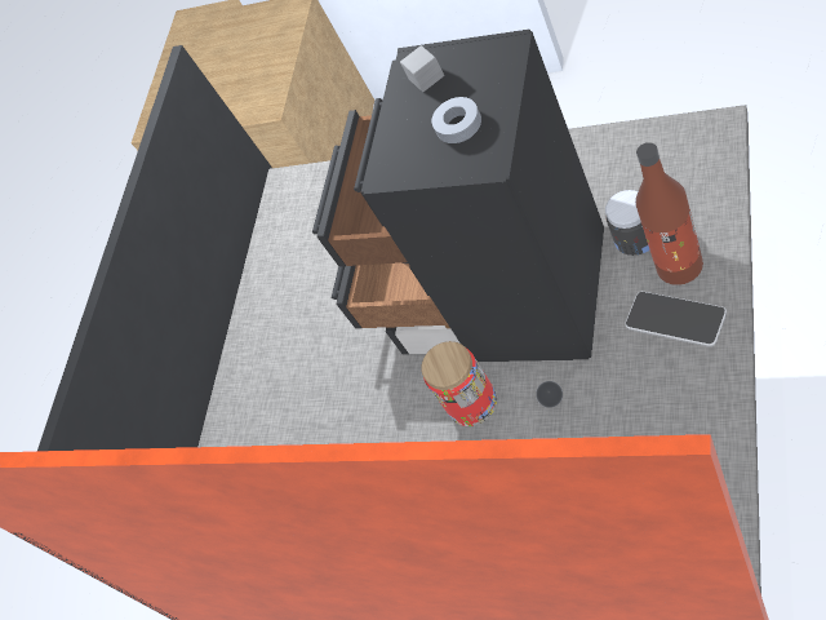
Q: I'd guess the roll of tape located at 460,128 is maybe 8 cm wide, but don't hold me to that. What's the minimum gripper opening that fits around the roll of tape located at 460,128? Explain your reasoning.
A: Distance from the camera ≈ 142.1 cm
Opposite edges: (435, 130), (477, 110)
Apparent size = sqrt((477 - 435)^2 + (130 - 110)^2) = 47 px
Focal length ≈ 1070 px
Actual size = distance from the camera * apparent size / focal length = 142.1 * 47 / 1070 = 6.2 cm
